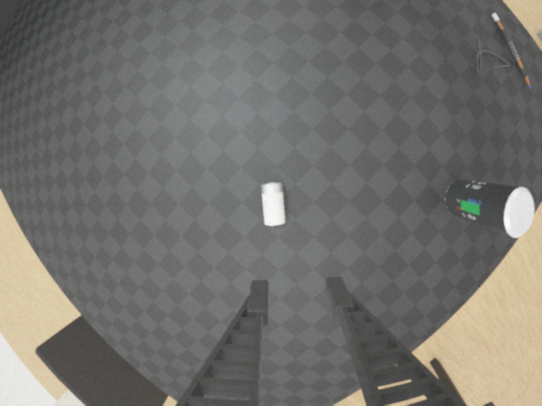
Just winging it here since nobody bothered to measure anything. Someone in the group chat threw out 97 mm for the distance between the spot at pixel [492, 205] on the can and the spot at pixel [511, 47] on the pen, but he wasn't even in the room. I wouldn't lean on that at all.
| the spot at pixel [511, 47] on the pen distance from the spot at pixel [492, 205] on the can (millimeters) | 328 |
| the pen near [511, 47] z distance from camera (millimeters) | 250 |
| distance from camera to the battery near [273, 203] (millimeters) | 312 |
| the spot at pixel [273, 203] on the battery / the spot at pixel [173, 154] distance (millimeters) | 158 |
